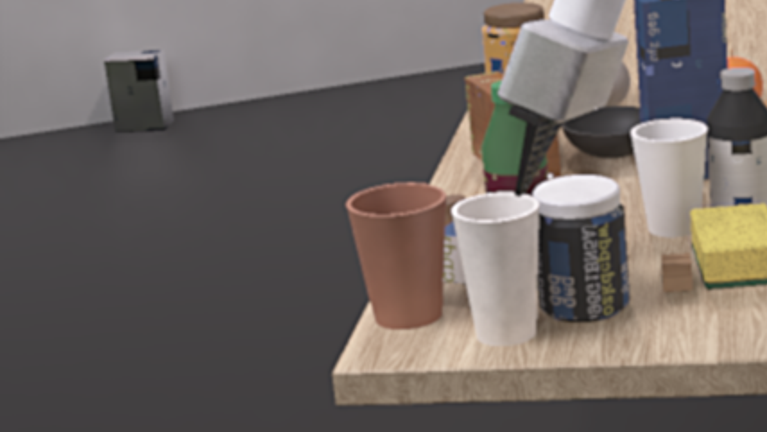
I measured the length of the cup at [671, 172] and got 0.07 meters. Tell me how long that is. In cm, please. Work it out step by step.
Physical size = 7.0 cm (given)
There's nothing to calculate: the length is 7.0 cm.
